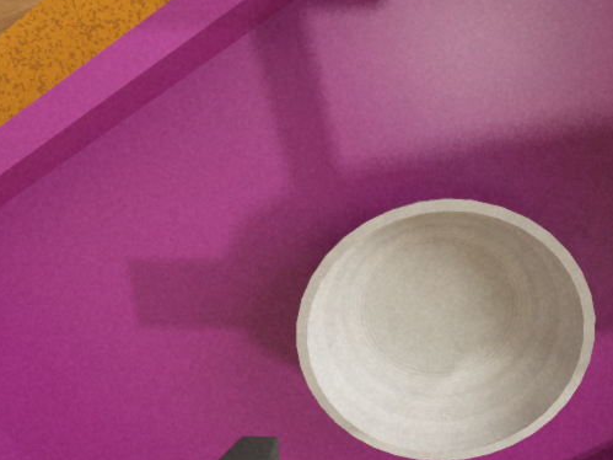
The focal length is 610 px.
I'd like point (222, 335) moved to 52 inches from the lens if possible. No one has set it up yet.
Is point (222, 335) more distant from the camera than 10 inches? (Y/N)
N
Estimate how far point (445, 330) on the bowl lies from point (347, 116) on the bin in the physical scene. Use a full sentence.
The distance from point (347, 116) on the bin to point (445, 330) on the bowl is 2.8 inches.
